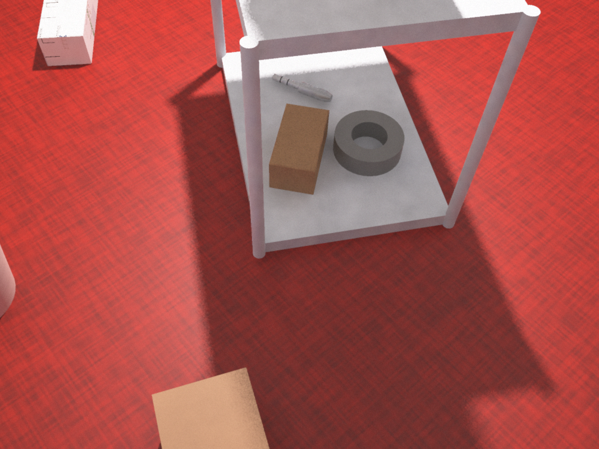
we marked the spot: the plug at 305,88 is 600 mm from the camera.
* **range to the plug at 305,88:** 600 mm
